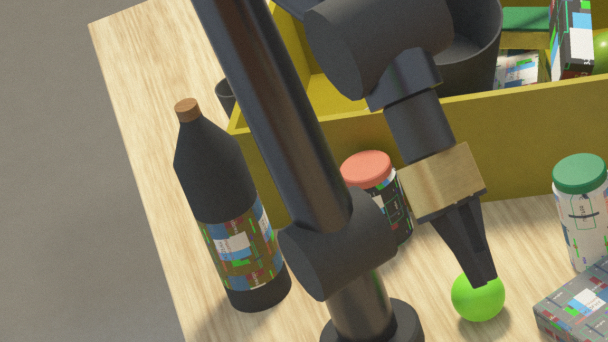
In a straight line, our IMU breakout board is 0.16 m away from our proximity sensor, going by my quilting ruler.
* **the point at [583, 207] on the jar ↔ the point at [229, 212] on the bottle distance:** 0.44 m
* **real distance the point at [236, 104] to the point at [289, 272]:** 0.25 m
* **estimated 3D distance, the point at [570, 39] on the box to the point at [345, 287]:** 0.46 m
